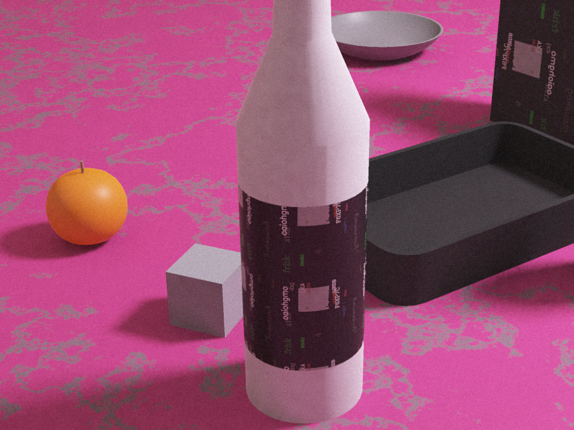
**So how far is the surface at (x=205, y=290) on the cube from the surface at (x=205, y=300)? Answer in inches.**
0.3 in.

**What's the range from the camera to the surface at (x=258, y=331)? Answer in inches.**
23.1 in.

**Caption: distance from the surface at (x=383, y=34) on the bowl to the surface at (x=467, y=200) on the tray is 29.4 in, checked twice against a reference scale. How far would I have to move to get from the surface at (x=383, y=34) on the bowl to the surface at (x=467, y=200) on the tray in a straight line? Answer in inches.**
29.4 in.

